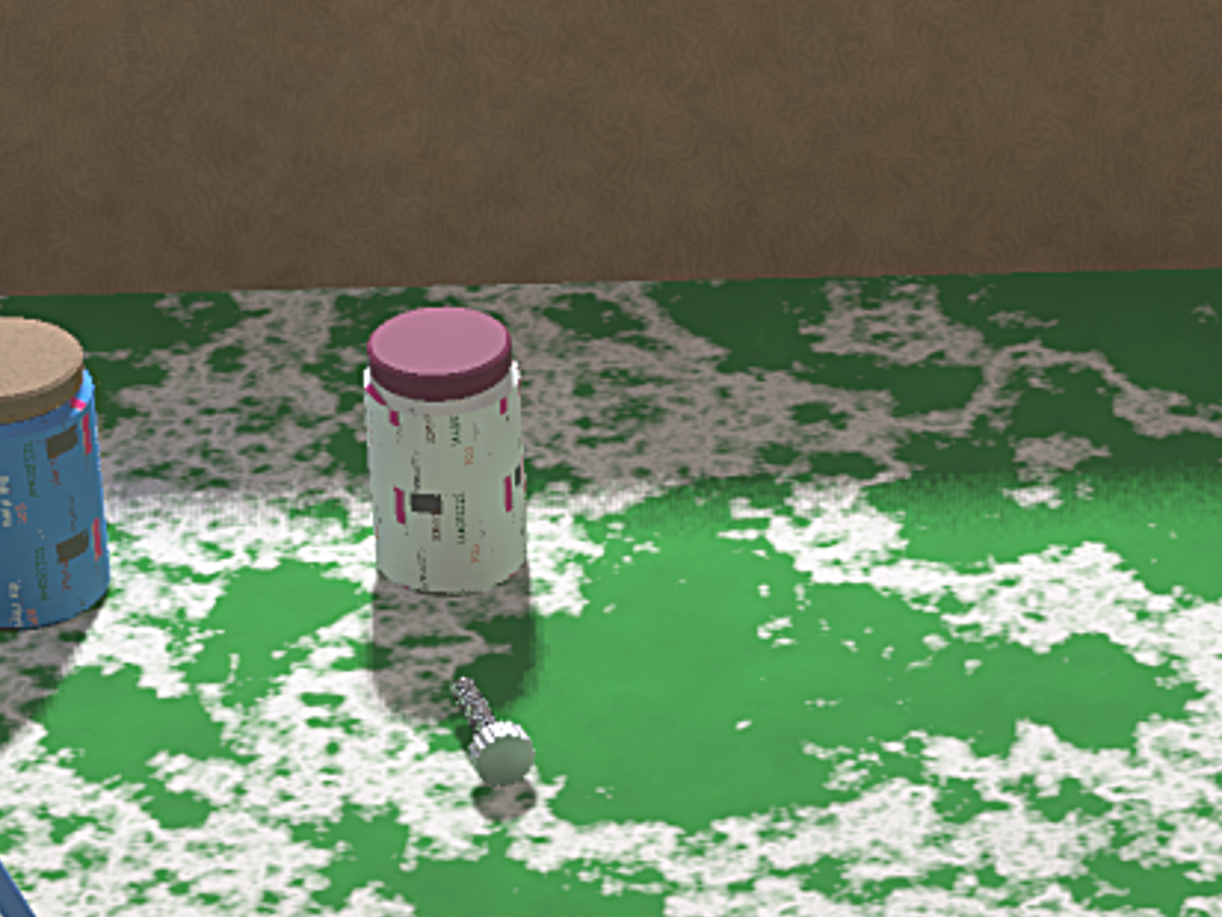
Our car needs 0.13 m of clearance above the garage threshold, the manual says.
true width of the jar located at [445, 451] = 0.07 m
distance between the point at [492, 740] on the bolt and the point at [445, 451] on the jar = 0.17 m
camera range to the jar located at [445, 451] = 2.85 m
